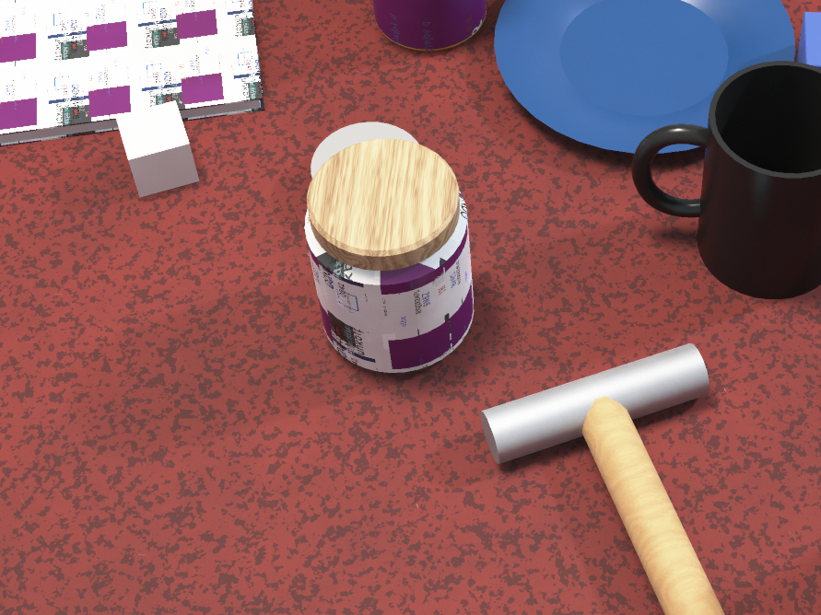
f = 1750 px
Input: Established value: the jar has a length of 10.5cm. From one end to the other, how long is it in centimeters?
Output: 10.5
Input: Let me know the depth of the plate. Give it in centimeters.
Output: 90.8
